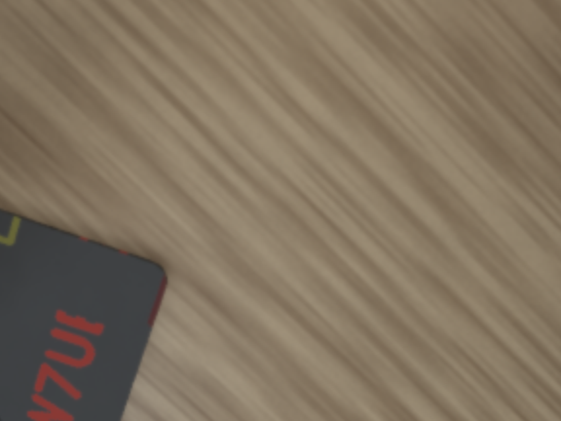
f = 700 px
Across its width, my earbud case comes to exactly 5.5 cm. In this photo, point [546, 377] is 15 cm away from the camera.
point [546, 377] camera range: 15 cm
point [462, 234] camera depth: 14 cm
